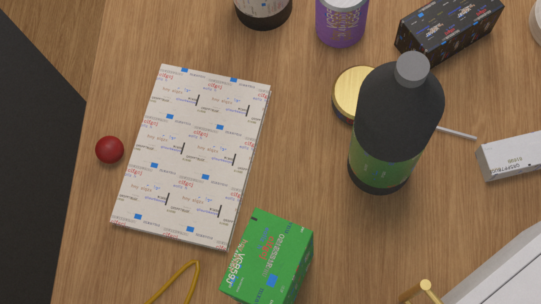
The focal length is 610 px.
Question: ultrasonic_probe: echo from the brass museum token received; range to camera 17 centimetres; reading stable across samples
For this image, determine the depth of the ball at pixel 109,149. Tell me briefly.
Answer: Roughly 84.2 centimetres from the viewpoint.

